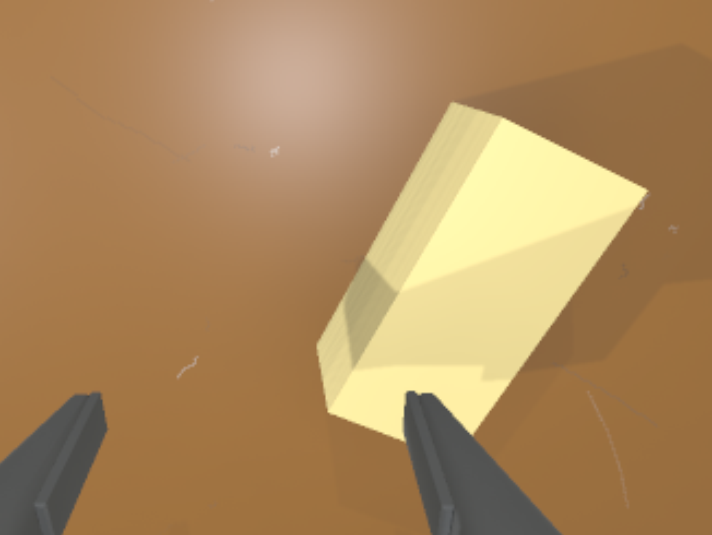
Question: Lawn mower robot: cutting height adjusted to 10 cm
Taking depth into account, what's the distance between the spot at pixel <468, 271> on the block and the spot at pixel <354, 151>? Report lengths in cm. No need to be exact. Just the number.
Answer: 5

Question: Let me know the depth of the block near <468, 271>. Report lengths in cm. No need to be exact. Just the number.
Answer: 14

